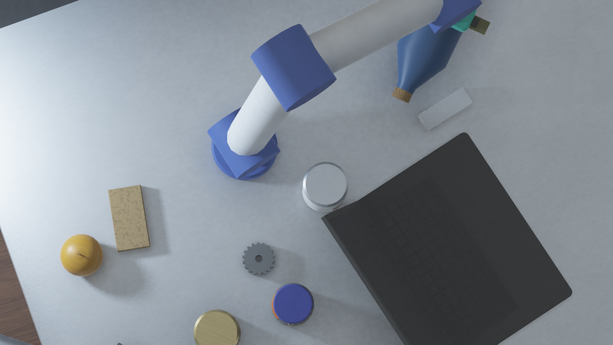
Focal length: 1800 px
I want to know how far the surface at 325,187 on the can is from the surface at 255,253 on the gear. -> approximately 0.17 m
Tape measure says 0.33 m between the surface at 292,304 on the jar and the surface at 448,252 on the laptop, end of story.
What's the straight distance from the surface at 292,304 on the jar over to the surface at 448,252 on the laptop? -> 0.33 m
